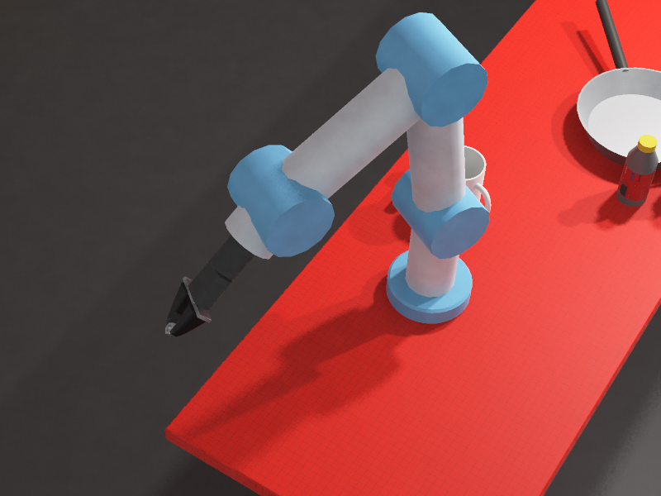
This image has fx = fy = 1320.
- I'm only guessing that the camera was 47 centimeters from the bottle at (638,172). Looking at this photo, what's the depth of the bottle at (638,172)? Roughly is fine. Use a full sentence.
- Along the camera's viewing axis, the bottle at (638,172) is 217 centimeters out.
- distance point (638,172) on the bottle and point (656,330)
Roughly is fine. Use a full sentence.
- The vector from point (638,172) on the bottle to point (656,330) has a length of 87 centimeters.
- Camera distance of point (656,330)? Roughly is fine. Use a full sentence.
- The depth at point (656,330) is 295 centimeters.
